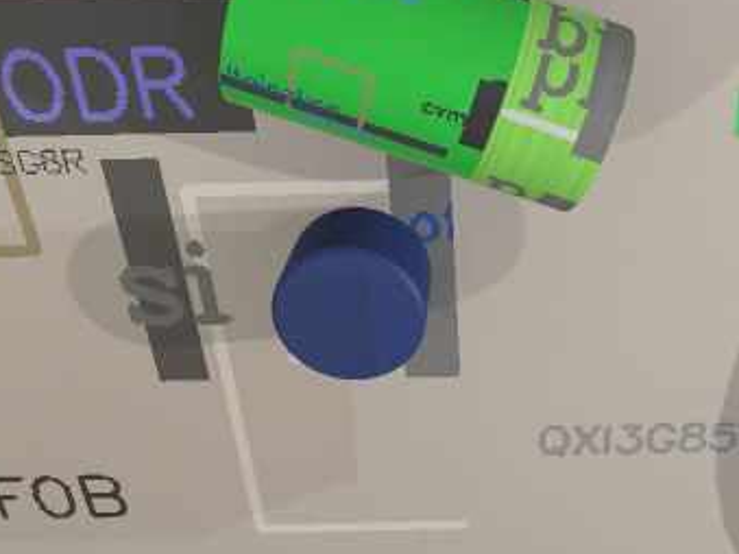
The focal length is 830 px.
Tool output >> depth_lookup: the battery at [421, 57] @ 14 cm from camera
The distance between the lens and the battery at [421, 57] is 14 cm.
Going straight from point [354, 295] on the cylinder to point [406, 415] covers 5.5 cm.
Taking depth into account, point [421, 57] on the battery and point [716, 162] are 7.8 cm apart.
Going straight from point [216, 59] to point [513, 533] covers 15 cm.
